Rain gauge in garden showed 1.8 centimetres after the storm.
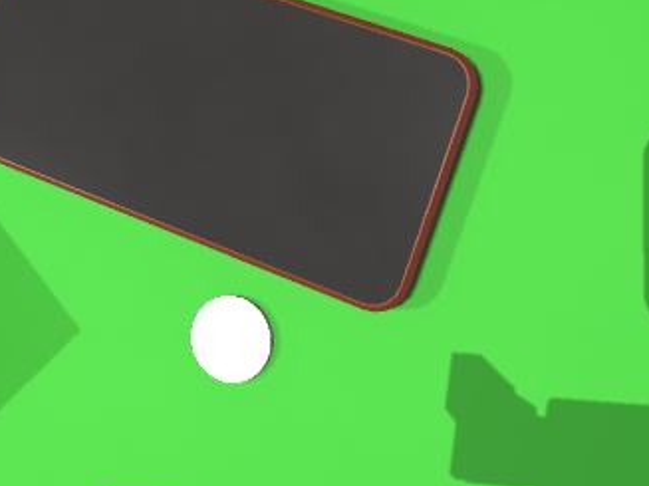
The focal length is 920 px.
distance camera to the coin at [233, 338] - 25.5 centimetres
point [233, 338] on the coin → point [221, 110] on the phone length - 6.1 centimetres
